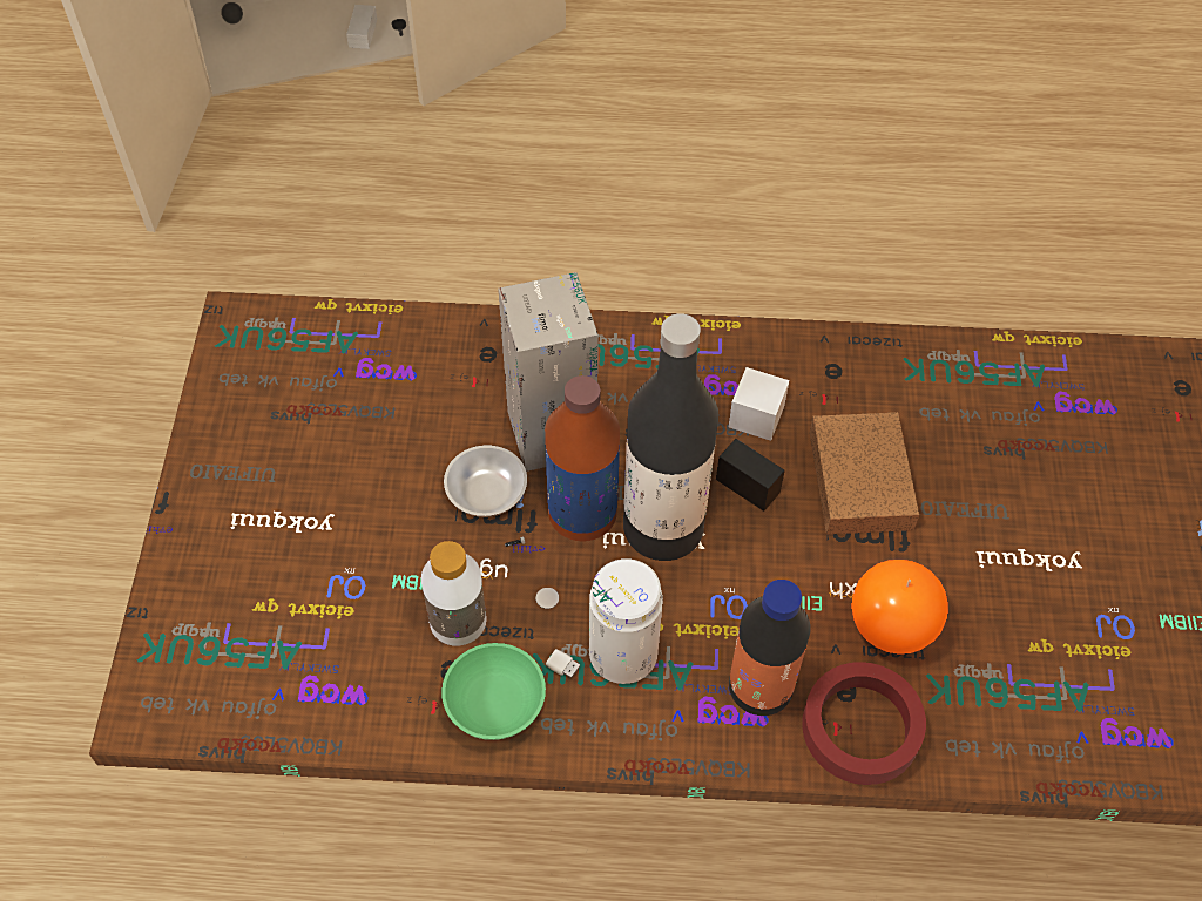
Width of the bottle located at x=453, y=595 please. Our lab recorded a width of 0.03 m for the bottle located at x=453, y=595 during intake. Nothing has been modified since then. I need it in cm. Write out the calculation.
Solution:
Physical size: about 3.0 cm, as given
Answer: 3.0 cm
